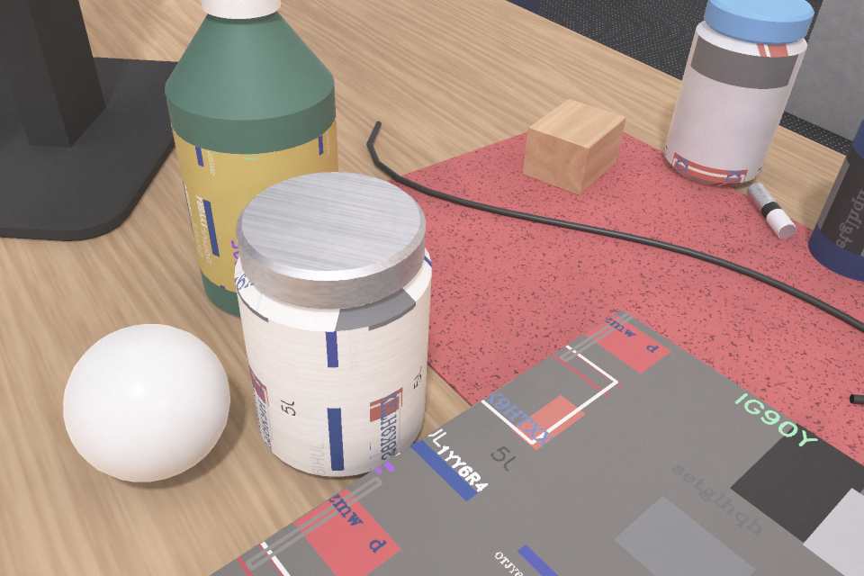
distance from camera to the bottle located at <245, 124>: 11.2 inches
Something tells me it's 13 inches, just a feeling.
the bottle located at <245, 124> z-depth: 11.2 inches
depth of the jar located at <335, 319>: 9.1 inches
